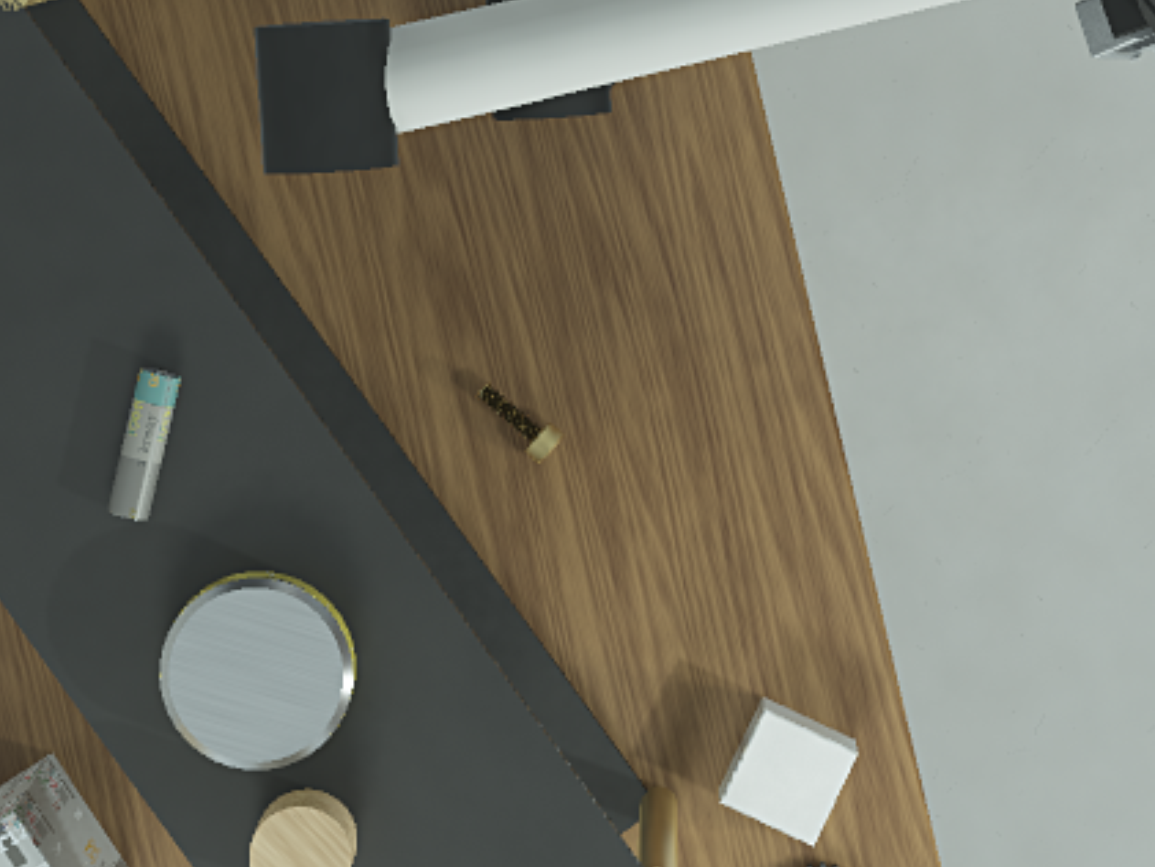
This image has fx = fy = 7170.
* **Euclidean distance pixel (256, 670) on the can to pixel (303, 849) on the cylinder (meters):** 0.08
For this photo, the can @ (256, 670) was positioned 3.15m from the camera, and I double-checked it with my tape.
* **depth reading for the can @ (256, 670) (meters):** 3.15
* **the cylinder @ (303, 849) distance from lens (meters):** 3.13
